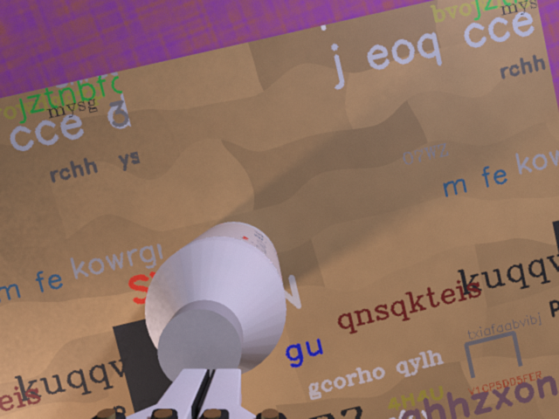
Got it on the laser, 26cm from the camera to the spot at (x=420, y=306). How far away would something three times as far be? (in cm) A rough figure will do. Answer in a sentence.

That comes to 78cm.

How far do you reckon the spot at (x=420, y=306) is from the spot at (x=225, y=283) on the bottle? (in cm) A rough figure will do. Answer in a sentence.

The segment joining the spot at (x=225, y=283) on the bottle and the spot at (x=420, y=306) has a length of 16cm.

